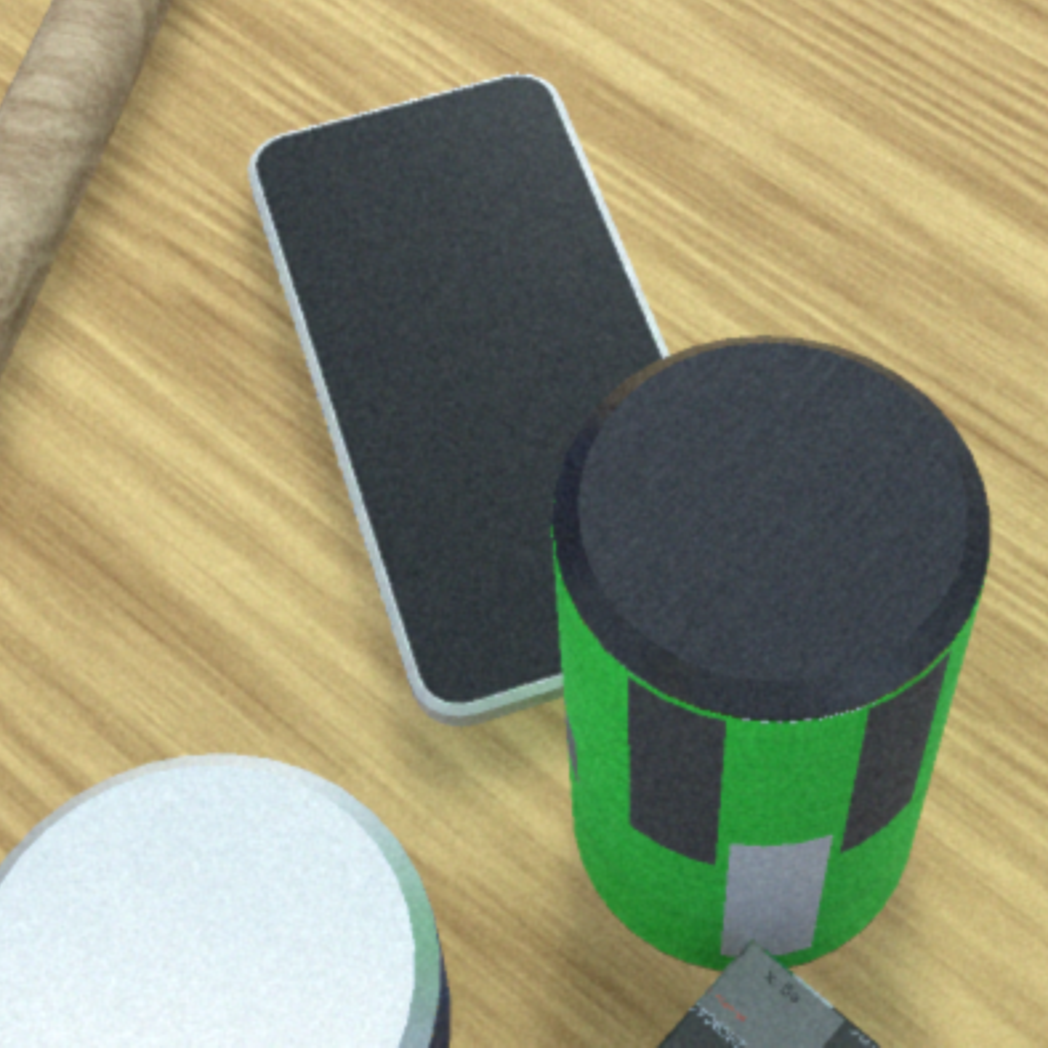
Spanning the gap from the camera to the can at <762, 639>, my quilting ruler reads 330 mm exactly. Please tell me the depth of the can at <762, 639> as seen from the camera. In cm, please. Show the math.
Distance from the camera ~ 33.0 cm (as stated)
So the depth is 33.0 cm.
